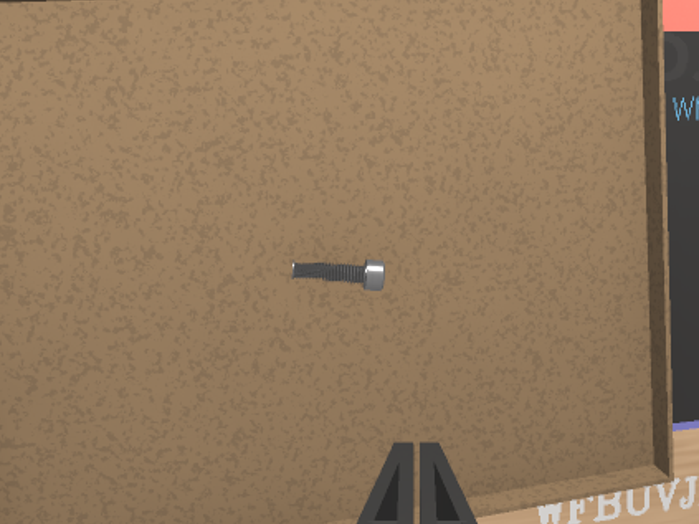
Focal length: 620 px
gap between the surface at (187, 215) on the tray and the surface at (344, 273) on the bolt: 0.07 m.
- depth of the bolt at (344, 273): 0.27 m.
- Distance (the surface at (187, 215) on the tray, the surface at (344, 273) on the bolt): 0.07 m.
